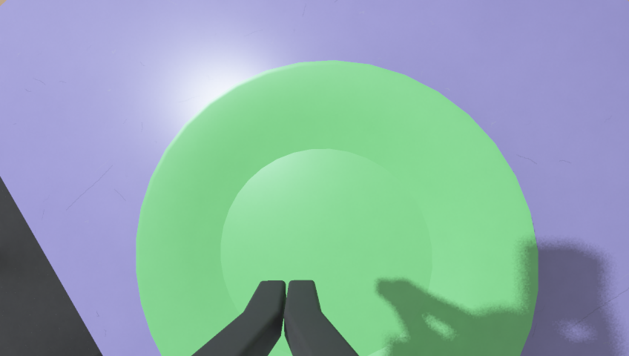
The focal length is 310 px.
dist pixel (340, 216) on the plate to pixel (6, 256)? about 1751 mm
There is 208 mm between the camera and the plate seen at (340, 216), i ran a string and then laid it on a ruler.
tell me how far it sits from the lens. 208 mm
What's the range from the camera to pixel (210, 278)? about 219 mm
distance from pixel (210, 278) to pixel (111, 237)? about 88 mm
